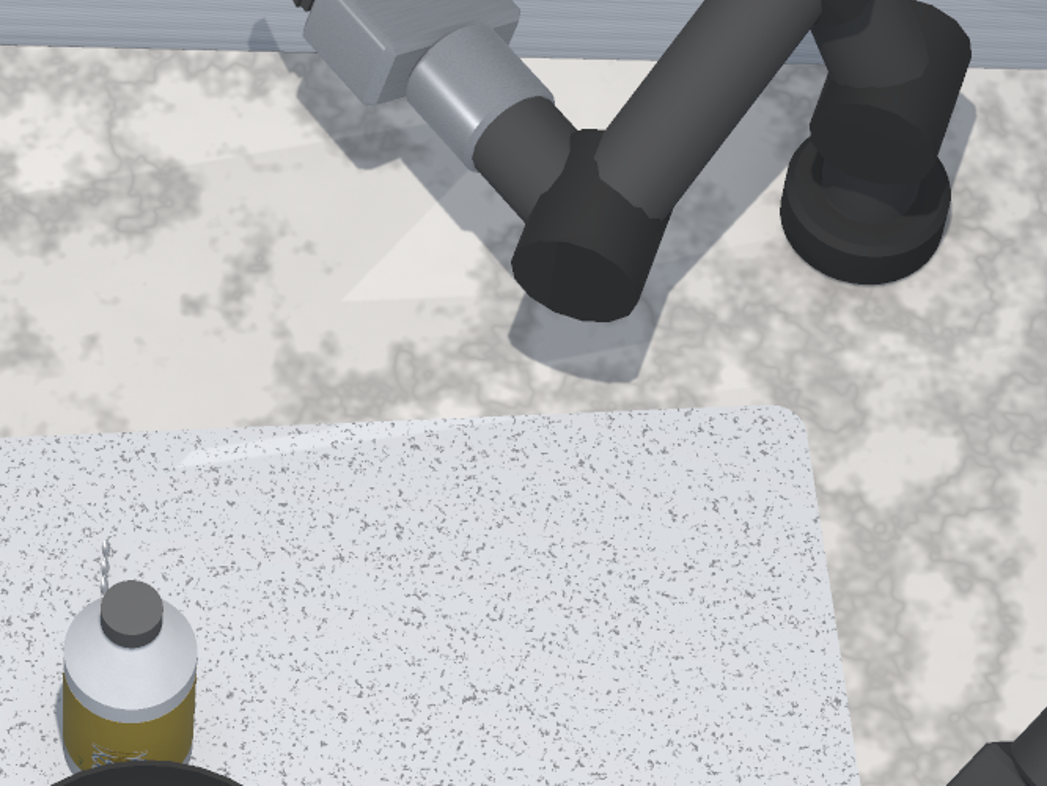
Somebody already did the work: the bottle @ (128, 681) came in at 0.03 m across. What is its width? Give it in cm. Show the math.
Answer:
True size ~ 3.0 cm, as given
Answer: 3.0 cm
